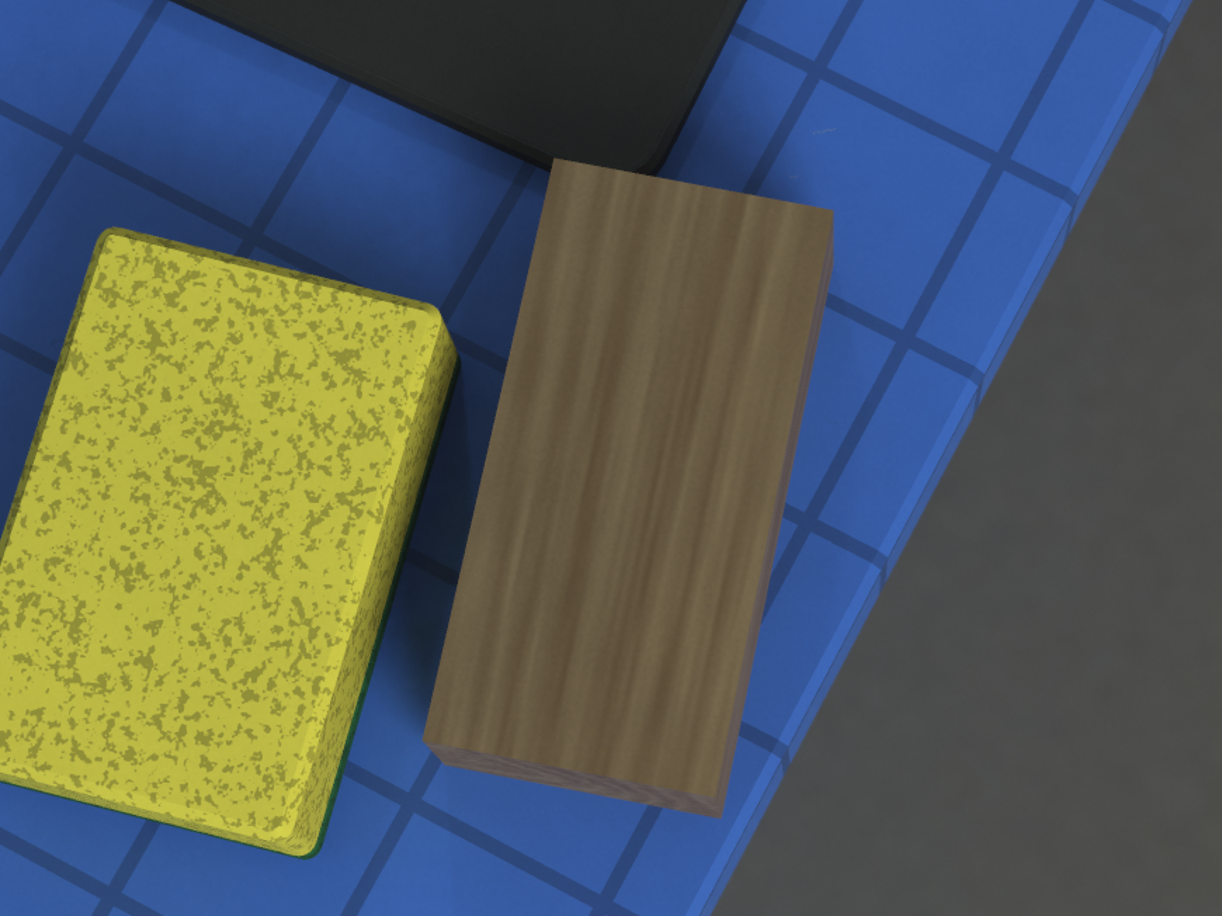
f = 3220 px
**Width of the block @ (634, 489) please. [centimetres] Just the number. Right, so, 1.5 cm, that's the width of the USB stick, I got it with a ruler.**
5.2

